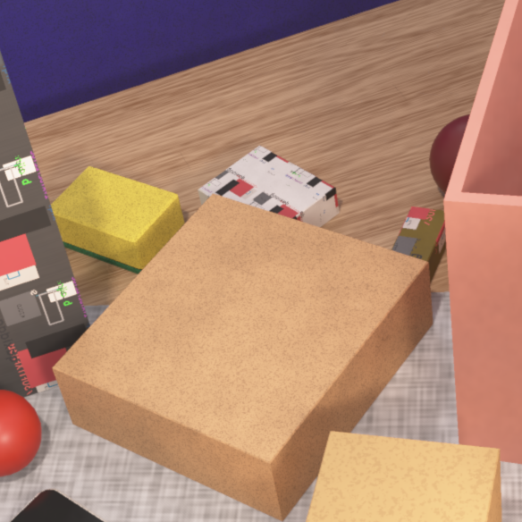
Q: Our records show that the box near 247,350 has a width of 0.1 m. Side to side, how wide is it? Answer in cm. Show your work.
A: Actual size = 10.0 cm (as stated)
There's nothing to calculate: the width is 10.0 cm.
